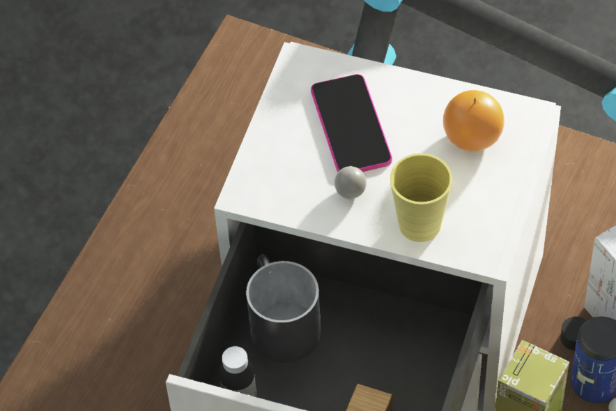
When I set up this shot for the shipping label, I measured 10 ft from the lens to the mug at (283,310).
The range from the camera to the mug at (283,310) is 10 ft.
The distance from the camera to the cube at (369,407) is 9 ft.
